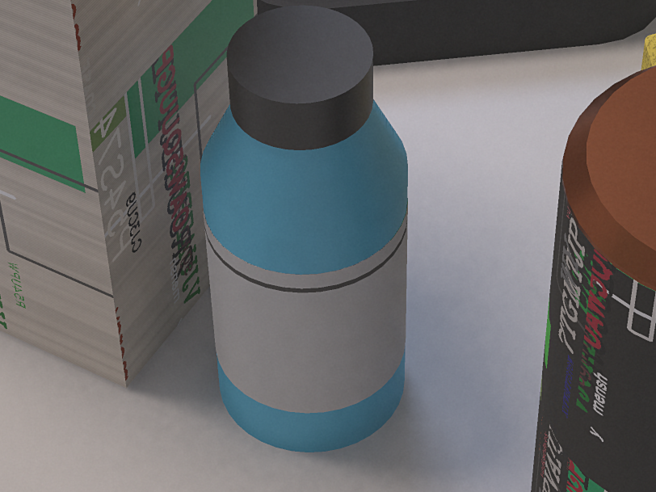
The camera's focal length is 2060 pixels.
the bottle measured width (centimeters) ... 4
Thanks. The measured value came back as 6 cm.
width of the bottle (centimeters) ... 6
